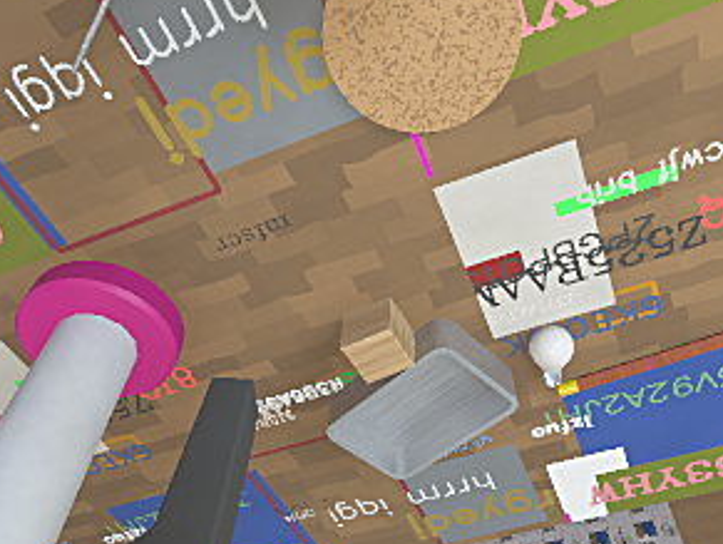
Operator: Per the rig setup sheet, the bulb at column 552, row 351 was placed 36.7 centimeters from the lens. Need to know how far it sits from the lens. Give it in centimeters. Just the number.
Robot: 36.7
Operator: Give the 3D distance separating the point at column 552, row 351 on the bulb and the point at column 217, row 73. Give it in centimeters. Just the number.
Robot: 22.7
